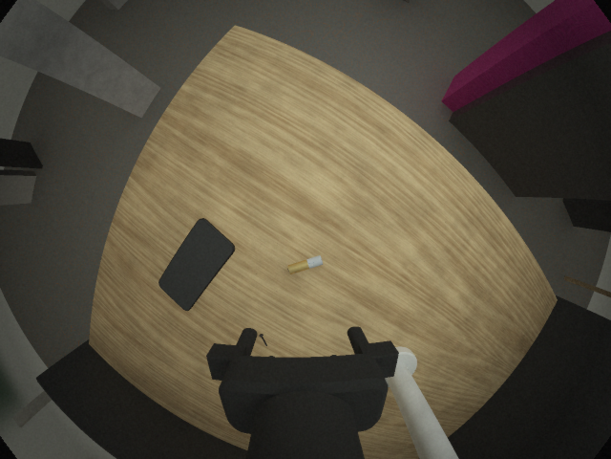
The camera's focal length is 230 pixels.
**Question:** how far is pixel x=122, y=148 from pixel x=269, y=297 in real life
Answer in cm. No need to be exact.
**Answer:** 166 centimeters

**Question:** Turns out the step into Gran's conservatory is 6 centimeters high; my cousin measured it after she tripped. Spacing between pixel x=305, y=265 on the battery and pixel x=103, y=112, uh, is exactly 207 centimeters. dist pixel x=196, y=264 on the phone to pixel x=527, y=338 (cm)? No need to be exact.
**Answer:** 83 centimeters

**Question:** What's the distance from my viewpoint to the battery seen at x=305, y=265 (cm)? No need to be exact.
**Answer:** 32 centimeters

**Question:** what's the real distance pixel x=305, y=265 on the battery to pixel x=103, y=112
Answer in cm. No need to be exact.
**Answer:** 207 centimeters

